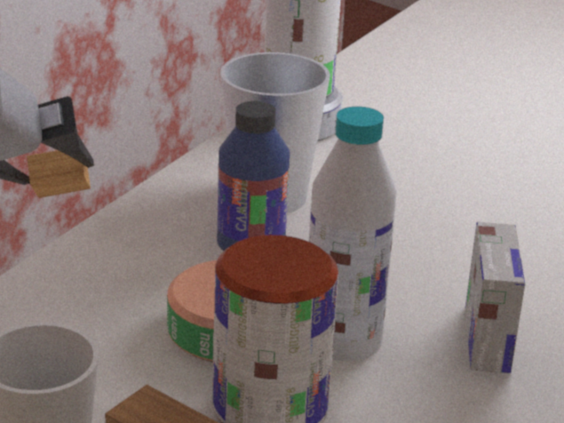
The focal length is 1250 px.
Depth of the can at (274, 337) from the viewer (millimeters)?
Around 733 mm
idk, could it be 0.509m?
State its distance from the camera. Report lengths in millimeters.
Around 733 mm
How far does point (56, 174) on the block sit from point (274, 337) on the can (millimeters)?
Around 222 mm
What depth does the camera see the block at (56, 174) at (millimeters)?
Around 861 mm
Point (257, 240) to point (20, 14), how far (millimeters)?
Around 652 mm
